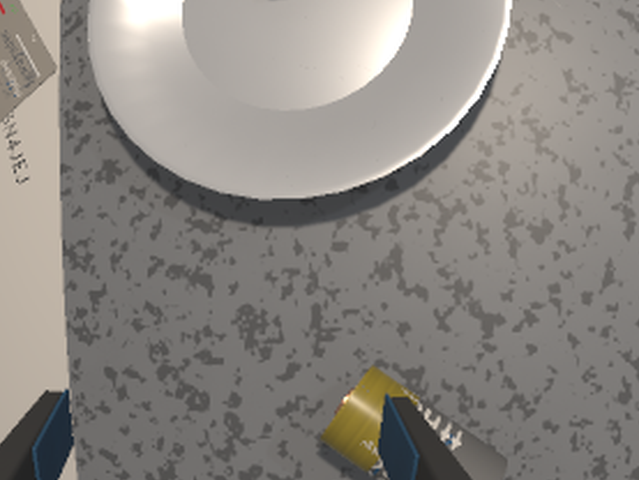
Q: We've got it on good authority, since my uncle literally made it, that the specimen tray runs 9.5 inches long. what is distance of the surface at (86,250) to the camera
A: 10.3 inches.
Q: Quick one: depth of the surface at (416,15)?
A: 9.4 inches.
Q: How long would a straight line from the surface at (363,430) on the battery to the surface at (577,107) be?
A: 5.8 inches.
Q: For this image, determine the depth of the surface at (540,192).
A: 9 inches.
